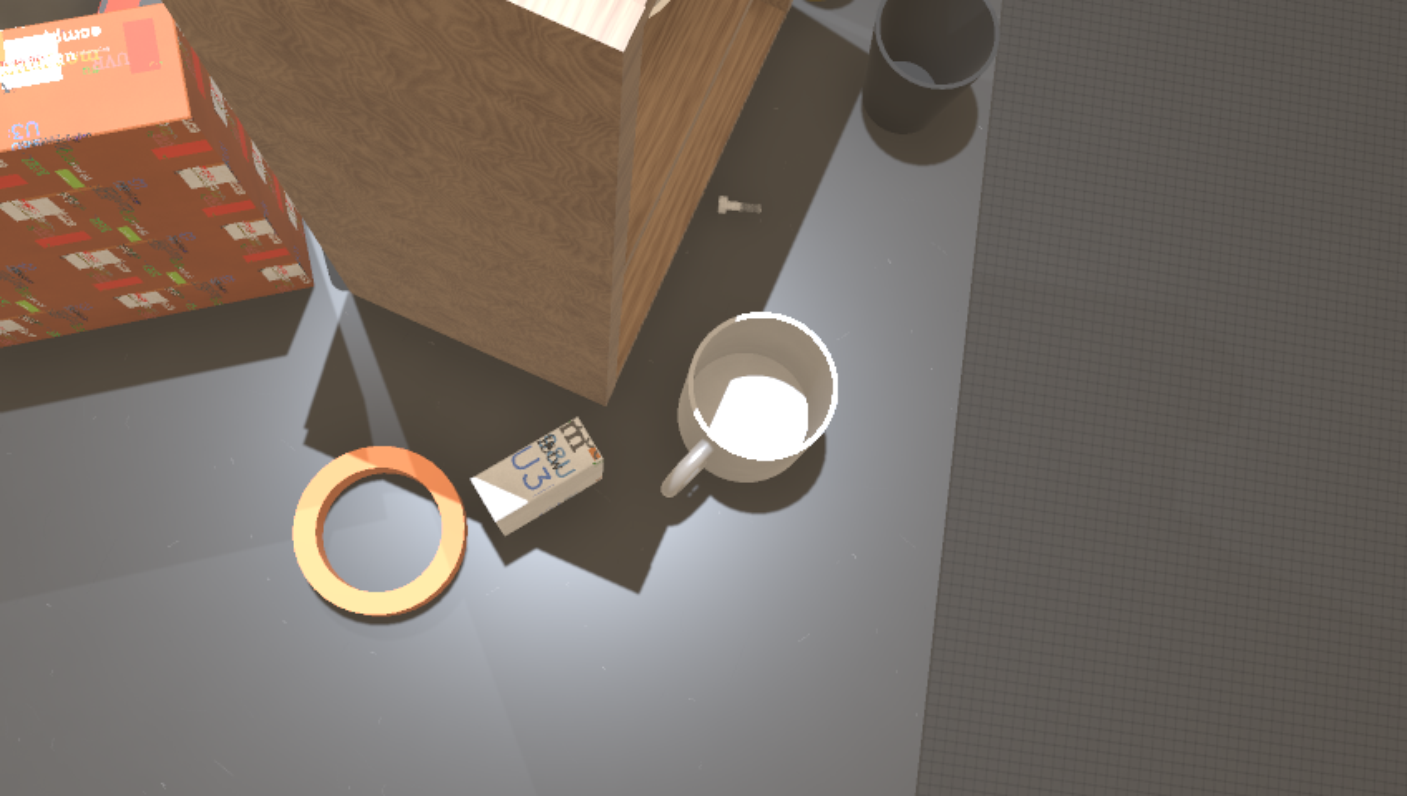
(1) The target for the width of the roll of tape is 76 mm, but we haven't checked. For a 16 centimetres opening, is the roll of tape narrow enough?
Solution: Yep
